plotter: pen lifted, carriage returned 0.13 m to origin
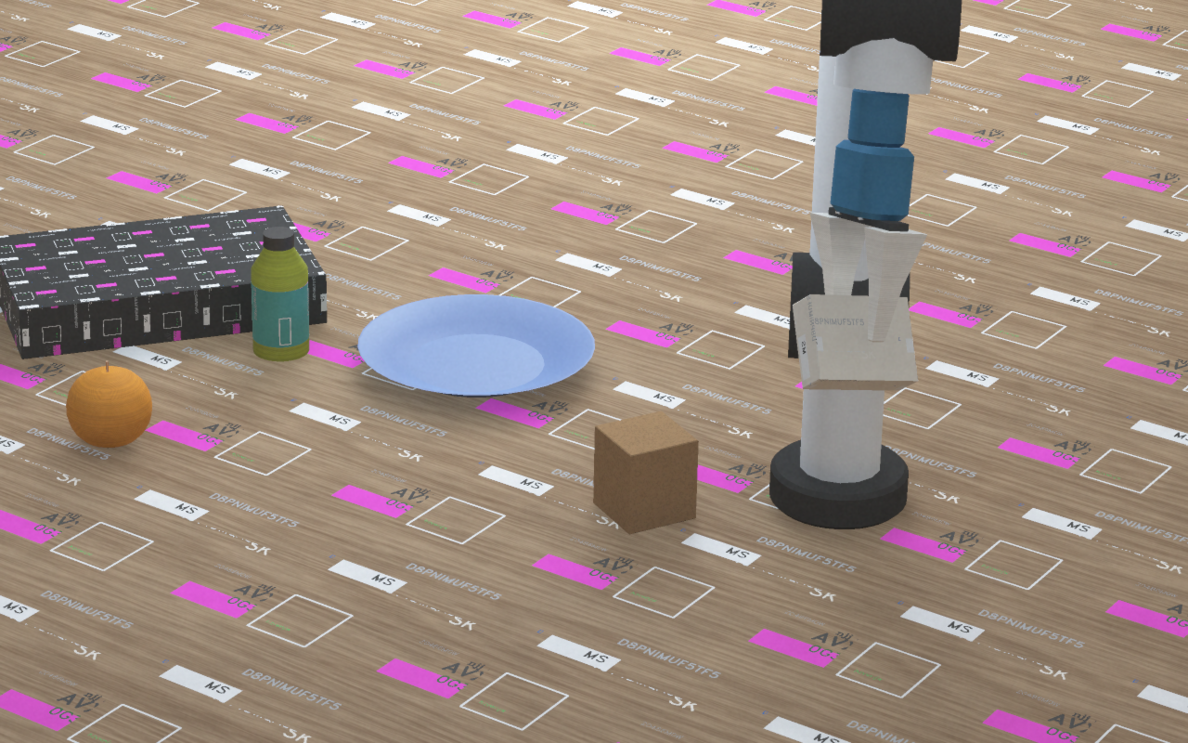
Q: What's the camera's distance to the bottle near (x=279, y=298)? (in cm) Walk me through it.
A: True size ≈ 13.2 cm
Endpoints: (278, 226), (281, 360)
Apparent size = √((281 - 278)² + (360 - 226)²) = 134 px
Focal length ≈ 3340 px
Depth = focal length × true size / apparent size = 3340 × 13.2 / 134 = 329.0 cm
